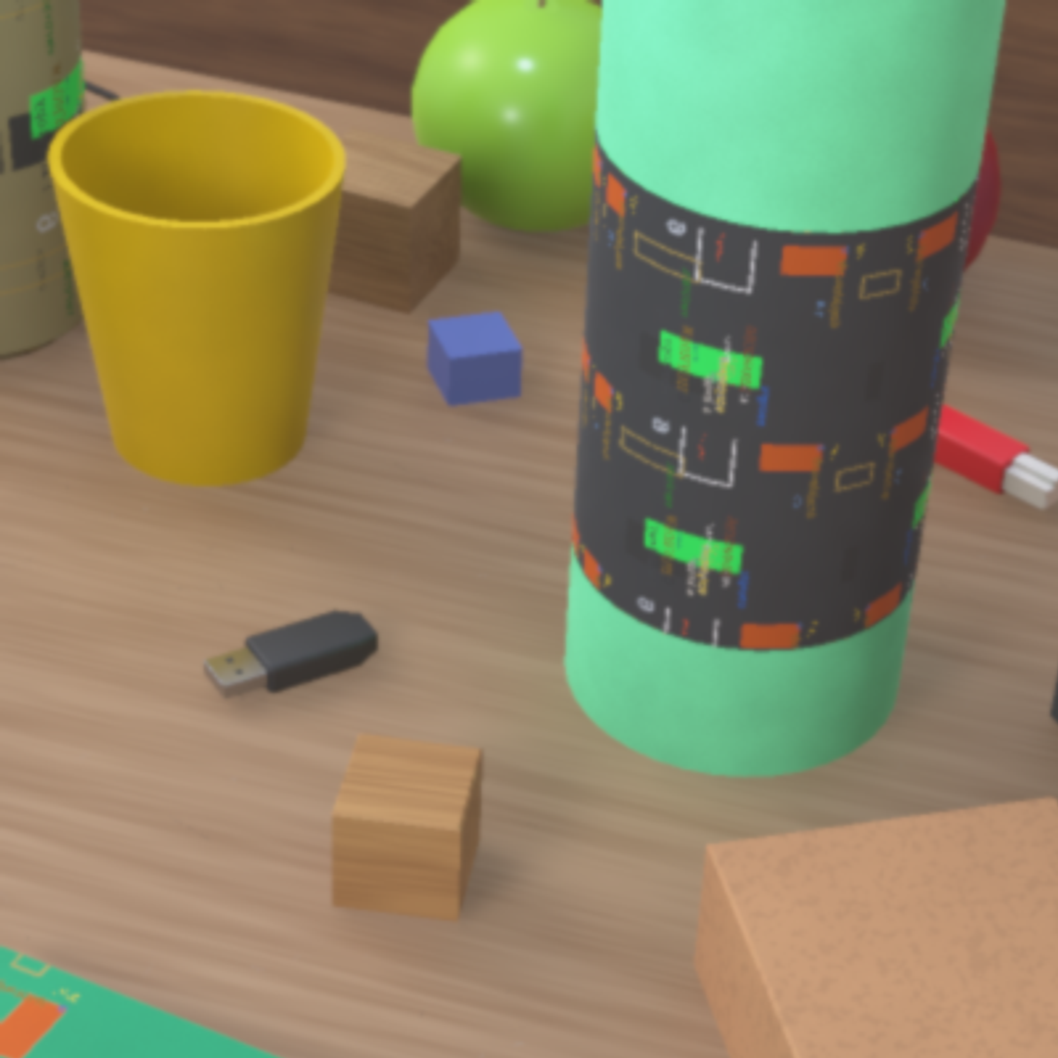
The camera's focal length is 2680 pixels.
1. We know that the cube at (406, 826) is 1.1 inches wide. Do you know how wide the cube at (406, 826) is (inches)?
1.1 inches, as you mentioned.
